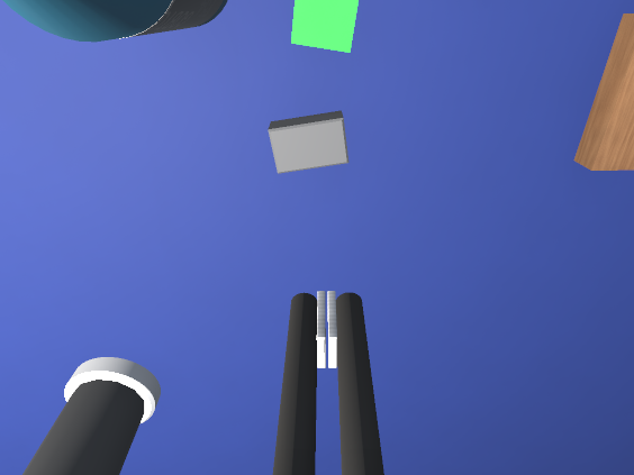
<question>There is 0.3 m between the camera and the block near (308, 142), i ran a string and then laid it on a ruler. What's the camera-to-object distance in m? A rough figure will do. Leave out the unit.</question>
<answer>0.3</answer>
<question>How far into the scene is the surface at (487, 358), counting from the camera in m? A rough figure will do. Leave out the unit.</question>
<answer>0.46</answer>
